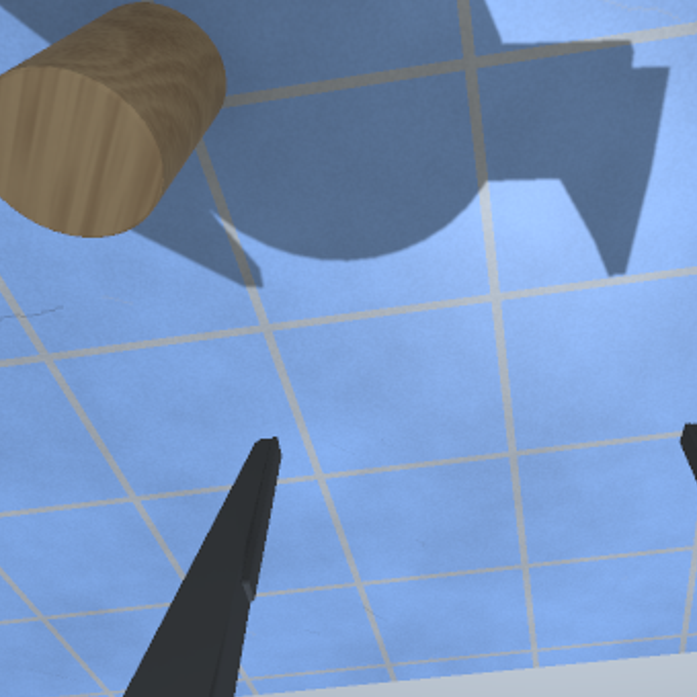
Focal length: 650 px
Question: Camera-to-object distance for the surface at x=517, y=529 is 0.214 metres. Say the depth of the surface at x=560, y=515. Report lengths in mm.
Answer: 208 millimeters.

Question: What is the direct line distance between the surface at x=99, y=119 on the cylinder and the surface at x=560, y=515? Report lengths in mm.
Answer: 177 millimeters.

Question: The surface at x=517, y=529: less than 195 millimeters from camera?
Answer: No.

